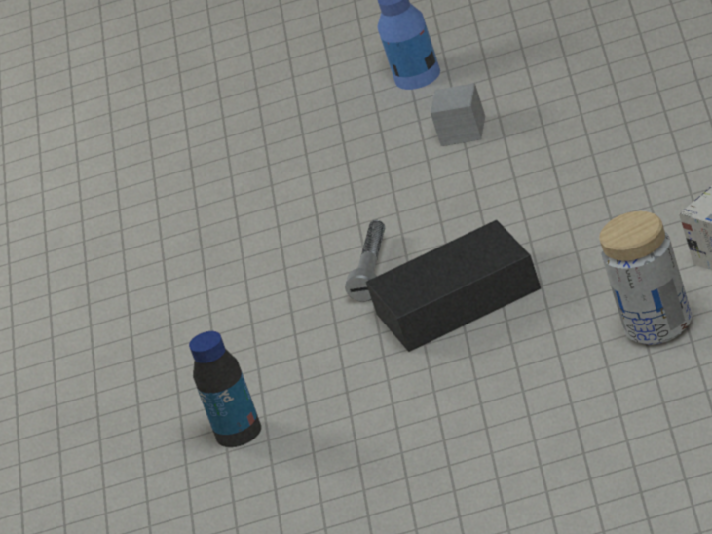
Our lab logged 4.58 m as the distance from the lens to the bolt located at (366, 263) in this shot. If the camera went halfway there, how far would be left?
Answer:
2.29 m.
